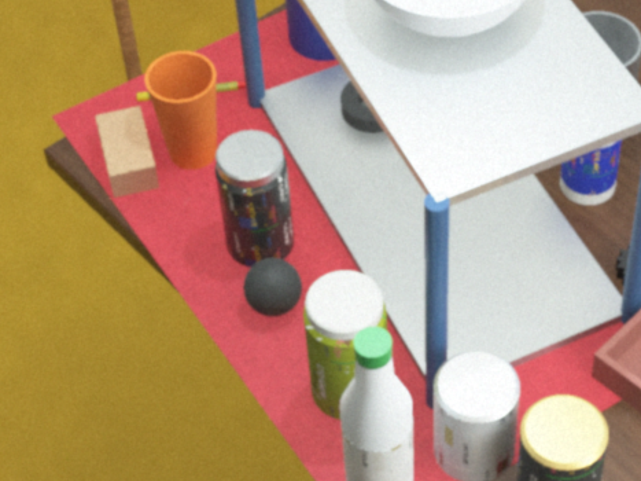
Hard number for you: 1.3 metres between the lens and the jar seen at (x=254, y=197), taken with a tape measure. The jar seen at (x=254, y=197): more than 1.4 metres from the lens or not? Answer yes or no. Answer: No
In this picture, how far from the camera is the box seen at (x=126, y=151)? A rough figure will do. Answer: It's 1.4 metres away.
